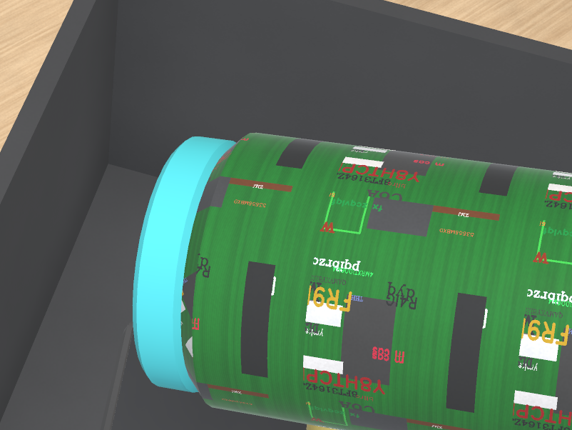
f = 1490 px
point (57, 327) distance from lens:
54.8 centimetres
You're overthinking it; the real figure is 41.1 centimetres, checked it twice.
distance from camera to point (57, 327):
41.1 centimetres
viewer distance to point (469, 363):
29.9 centimetres
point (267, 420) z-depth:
37.2 centimetres
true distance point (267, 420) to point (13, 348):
6.8 centimetres
